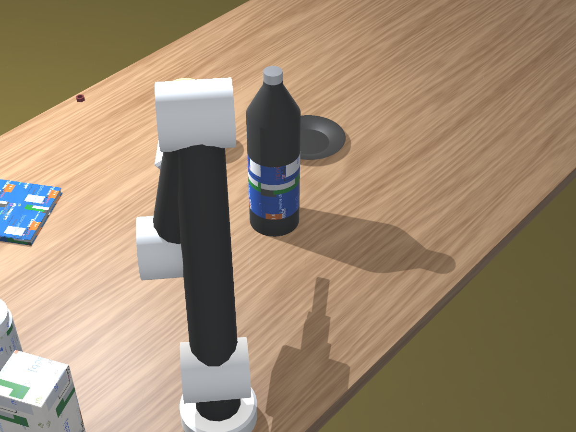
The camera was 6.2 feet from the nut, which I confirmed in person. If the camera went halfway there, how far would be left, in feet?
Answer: 3.1 feet
